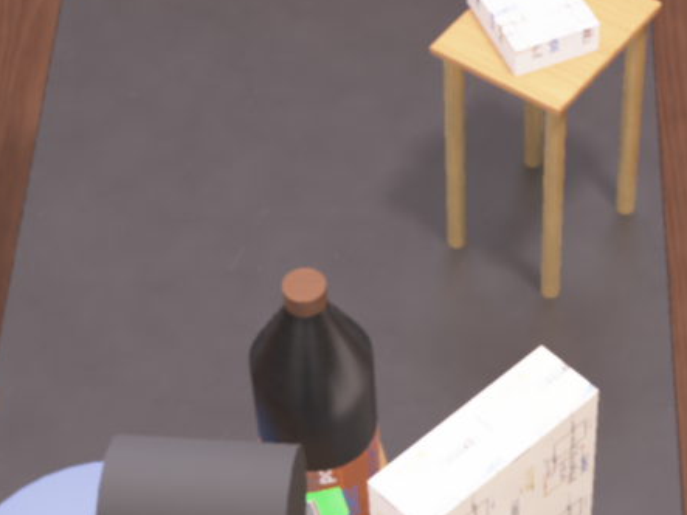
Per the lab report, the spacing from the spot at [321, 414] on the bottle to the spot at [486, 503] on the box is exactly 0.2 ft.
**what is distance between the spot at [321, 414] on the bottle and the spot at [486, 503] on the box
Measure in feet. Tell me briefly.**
0.2 ft, as you mentioned.

